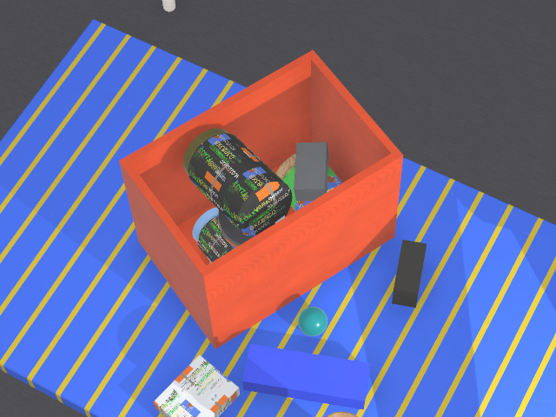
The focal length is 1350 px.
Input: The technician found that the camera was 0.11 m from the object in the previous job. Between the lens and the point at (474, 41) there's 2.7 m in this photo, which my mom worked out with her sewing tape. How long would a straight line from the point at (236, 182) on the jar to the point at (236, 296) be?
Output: 0.14 m
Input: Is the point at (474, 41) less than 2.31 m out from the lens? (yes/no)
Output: No
